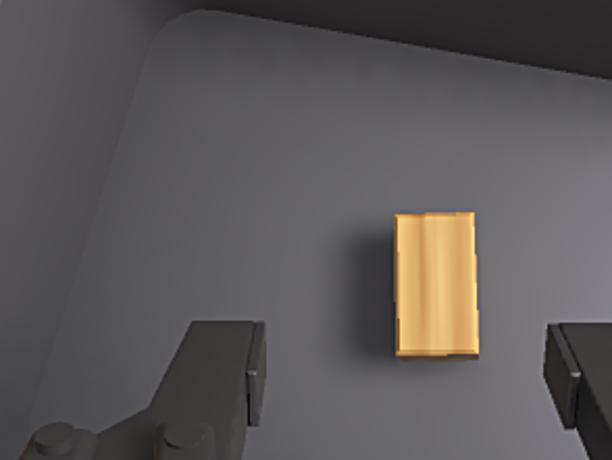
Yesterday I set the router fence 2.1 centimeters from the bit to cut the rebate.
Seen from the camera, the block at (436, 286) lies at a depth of 25.3 centimeters.
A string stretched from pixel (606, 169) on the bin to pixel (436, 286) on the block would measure 7 centimeters.
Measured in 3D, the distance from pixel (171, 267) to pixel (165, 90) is 6.2 centimeters.
